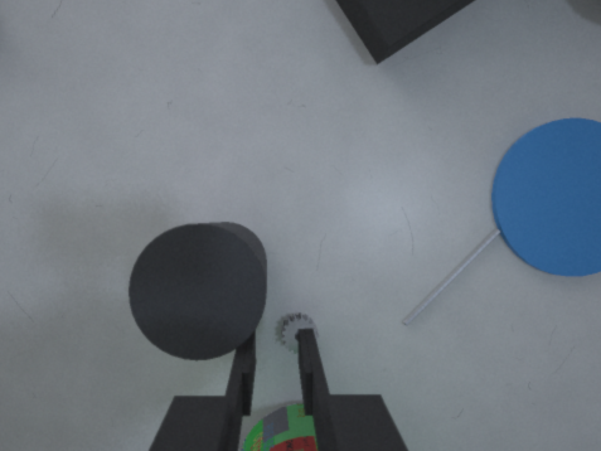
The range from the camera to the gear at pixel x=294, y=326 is 20.5 cm.
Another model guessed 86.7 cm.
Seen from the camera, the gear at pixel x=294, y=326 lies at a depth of 20.5 cm.
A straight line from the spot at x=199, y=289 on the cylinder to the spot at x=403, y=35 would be 15.8 cm long.
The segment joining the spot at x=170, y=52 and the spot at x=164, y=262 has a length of 13.7 cm.
